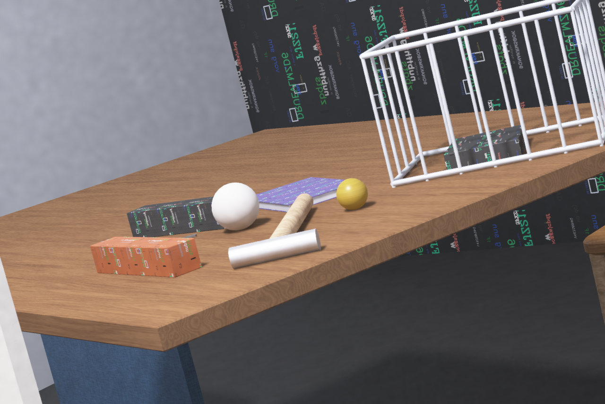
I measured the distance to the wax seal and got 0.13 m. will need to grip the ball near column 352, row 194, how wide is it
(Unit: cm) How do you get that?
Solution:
Distance ~ 212.4 cm
Endpoints: (336, 194), (367, 194)
Apparent size = 367 - 336 = 31 px
Focal length ~ 1580 px
Real size = distance * apparent size / focal length = 212.4 * 31 / 1580 = 4.2 cm
